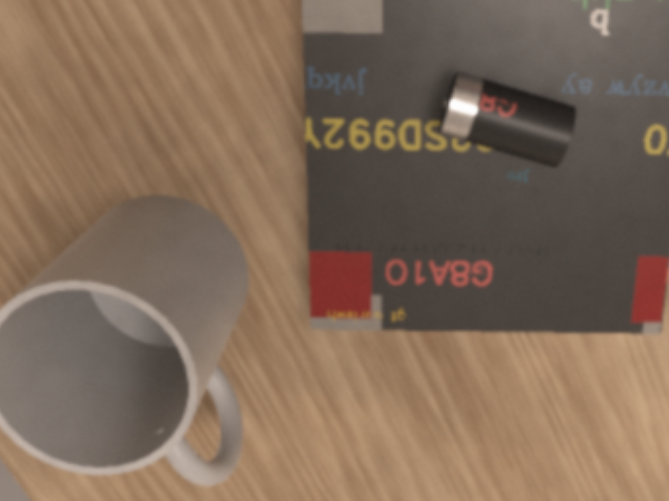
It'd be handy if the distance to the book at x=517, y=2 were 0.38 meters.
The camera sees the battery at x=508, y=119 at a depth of 0.35 meters.
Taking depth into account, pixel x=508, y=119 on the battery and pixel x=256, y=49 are 0.11 meters apart.
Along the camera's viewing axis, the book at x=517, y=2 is 0.36 meters out.
